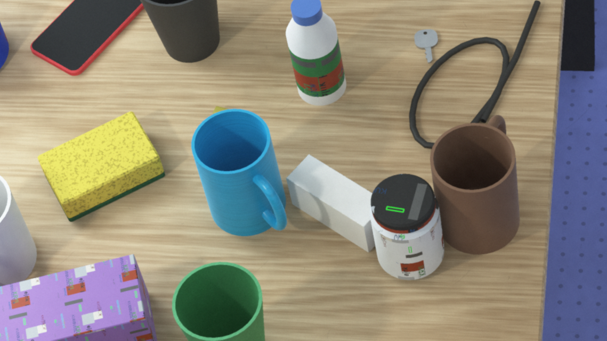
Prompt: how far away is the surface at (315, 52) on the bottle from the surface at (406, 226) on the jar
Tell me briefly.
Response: ~0.8 ft

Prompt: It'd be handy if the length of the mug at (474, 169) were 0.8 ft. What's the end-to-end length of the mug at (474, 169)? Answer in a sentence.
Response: It measures roughly 0.4 ft.

